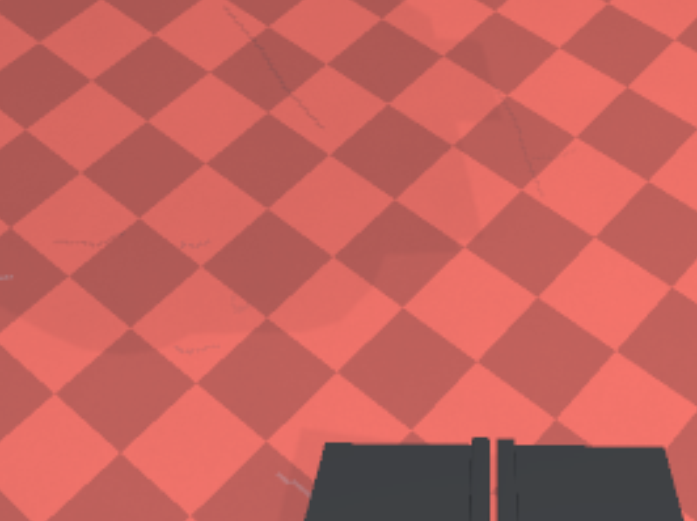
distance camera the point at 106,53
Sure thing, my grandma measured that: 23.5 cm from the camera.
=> 23.5 cm
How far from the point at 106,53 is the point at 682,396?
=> around 12.8 cm
